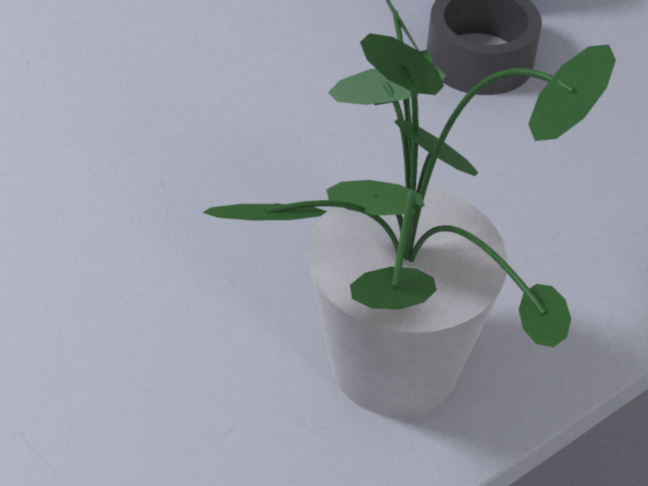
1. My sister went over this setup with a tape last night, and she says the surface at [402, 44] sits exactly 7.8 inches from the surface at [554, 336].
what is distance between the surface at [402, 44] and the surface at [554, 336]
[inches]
Straight line: 7.8 inches.
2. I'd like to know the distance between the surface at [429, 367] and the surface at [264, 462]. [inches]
It comes to 5.3 inches.
